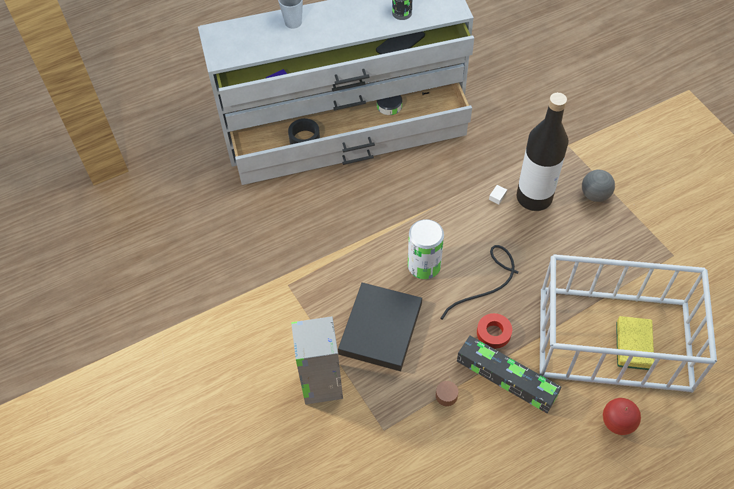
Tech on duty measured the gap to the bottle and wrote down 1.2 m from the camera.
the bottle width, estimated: 0.05 m
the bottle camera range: 1.2 m
